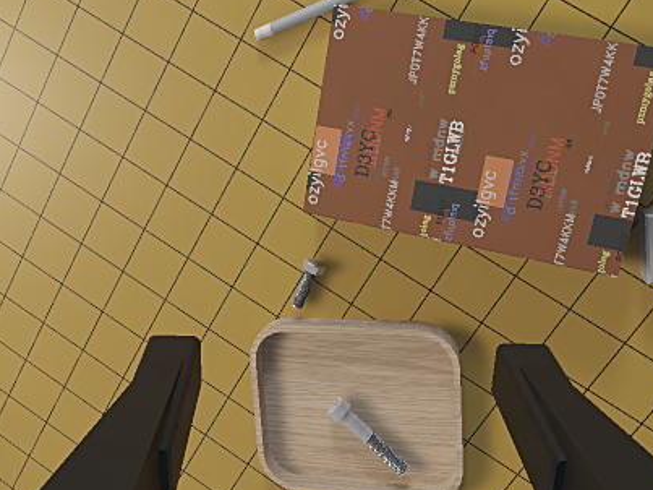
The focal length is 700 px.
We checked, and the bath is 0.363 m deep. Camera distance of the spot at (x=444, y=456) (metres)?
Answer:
Seen from the camera, the spot at (x=444, y=456) lies at a depth of 0.472 m.
